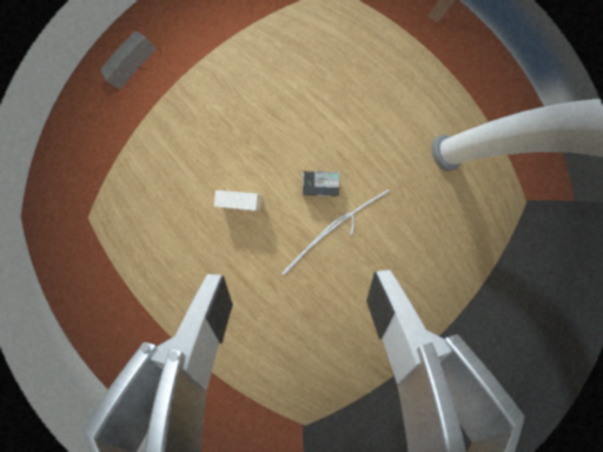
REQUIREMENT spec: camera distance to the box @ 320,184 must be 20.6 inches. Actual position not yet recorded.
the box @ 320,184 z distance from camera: 14.4 inches.
